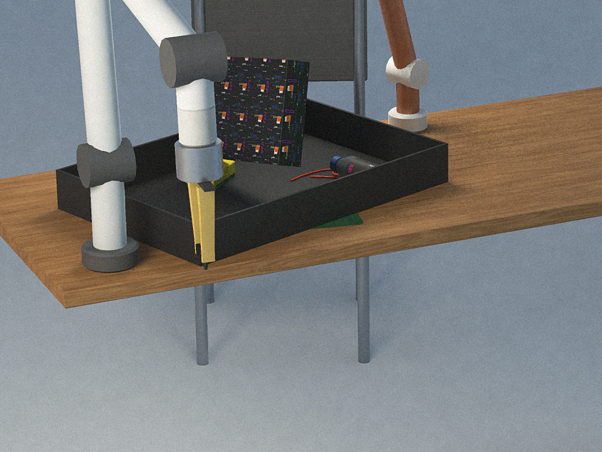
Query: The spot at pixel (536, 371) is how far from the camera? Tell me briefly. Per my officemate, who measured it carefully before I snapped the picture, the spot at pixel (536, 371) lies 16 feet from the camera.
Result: From what you told me, 16 feet.
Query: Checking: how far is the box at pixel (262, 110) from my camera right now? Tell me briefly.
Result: 12.4 feet.
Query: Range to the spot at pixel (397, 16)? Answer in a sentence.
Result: That's 13.1 feet.
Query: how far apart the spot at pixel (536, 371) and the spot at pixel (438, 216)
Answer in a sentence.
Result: I get 3.9 feet.
